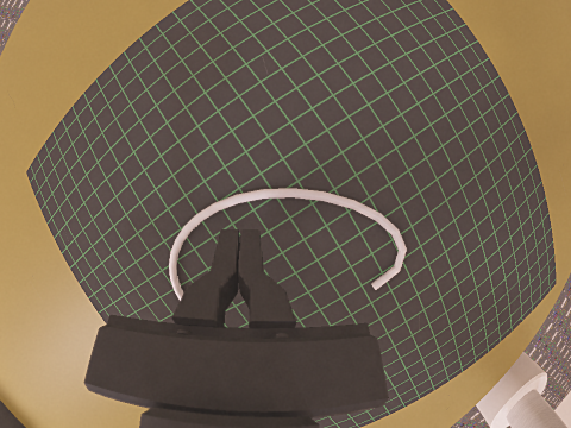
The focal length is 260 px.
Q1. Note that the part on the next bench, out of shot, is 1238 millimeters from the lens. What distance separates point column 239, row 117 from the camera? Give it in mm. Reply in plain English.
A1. 135 millimeters.

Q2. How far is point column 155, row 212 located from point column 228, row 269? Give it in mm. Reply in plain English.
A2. Close to 76 millimeters.

